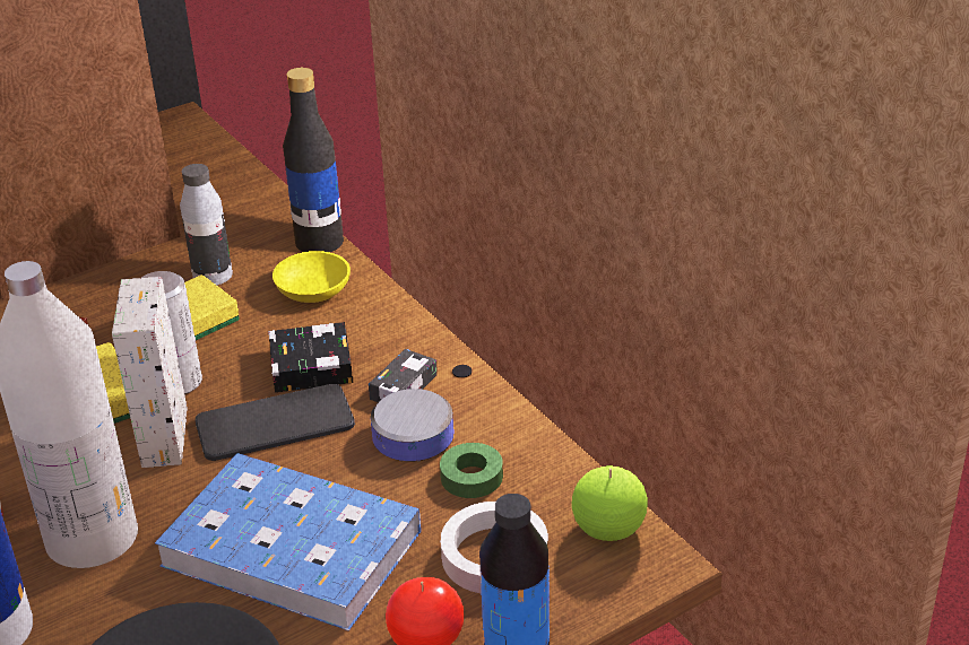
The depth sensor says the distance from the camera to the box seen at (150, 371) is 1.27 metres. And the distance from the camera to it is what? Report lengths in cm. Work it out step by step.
Depth: about 127.0 cm (given)
Answer: 127.0 cm
